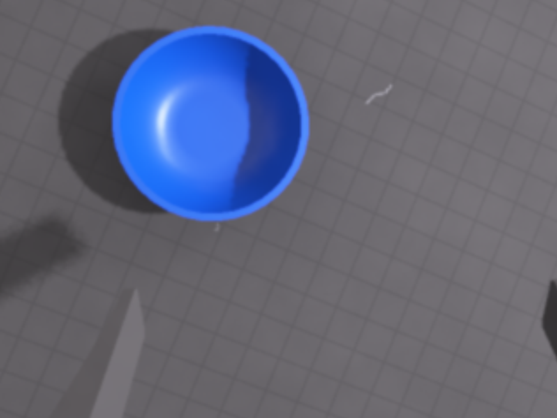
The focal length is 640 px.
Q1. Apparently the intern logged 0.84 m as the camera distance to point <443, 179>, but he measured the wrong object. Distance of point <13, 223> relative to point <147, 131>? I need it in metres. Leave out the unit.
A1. 0.07

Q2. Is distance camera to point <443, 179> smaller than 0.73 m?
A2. yes

